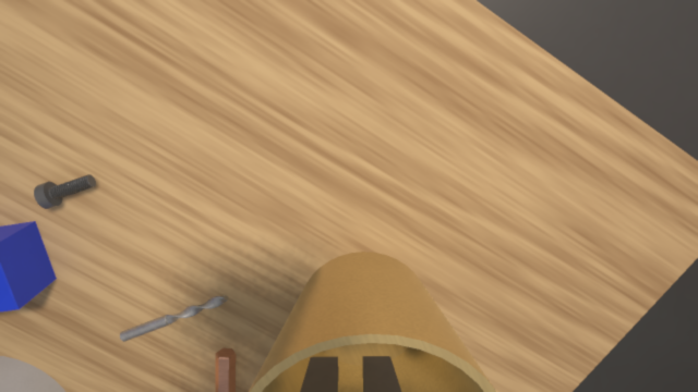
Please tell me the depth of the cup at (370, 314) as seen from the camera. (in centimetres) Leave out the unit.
16.1
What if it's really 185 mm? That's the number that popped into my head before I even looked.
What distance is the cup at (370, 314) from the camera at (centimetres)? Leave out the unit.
16.1
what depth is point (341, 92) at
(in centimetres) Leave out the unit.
21.3
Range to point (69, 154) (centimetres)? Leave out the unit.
22.1
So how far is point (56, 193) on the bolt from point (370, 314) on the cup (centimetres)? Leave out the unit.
15.1
